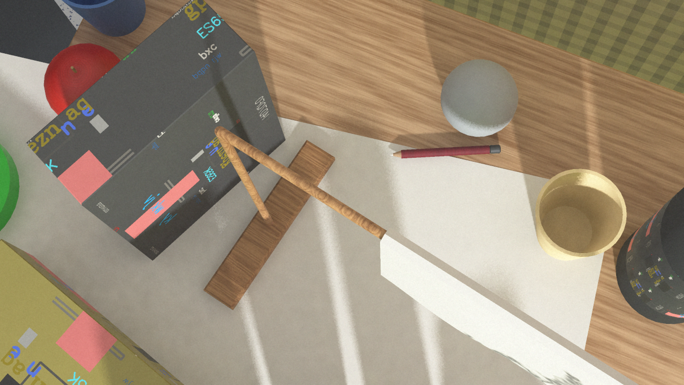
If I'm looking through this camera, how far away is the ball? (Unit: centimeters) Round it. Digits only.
87

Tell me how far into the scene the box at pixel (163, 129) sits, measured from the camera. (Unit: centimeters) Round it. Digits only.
72

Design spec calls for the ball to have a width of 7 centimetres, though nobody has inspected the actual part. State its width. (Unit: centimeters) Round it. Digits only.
6

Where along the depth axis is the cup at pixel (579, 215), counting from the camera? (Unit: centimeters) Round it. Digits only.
90

